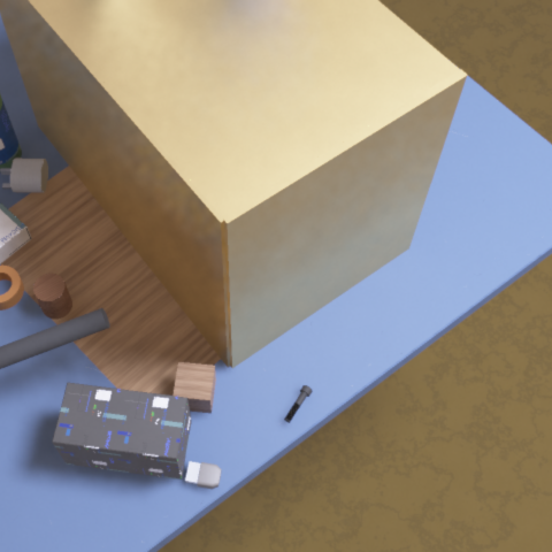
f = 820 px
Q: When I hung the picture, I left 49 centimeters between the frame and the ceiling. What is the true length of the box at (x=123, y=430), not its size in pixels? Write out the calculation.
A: Depth ≈ 82.9 cm
Edge pixels: (58, 421), (188, 439)
Apparent span = sqrt((188 - 58)^2 + (439 - 421)^2) = 131 px
Physical span = depth * apparent span / focal length = 82.9 * 131 / 820 = 13.2 cm
